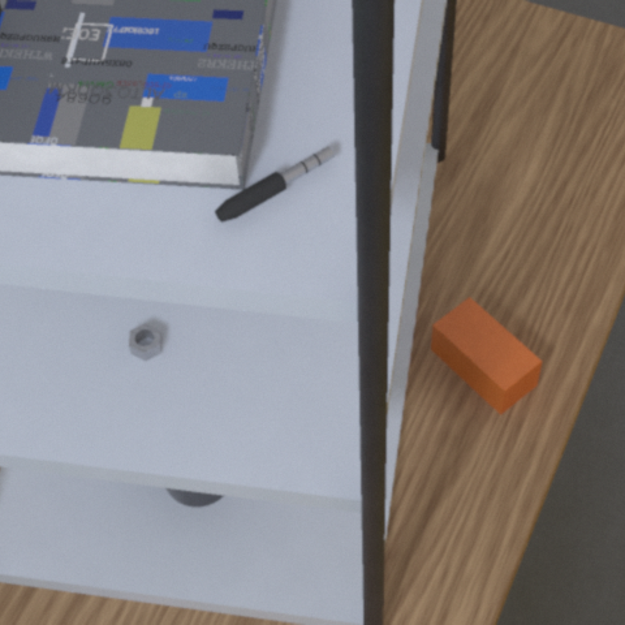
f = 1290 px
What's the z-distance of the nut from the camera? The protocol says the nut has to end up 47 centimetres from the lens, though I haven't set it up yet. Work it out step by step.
Real span: about 2.0 cm
Edge pixels: (129, 341), (162, 341)
Span in the image = 162 - 129 = 33 px
Distance from the camera = focal length * real span / span in the image = 1290 * 2.0 / 33 = 78.2 cm
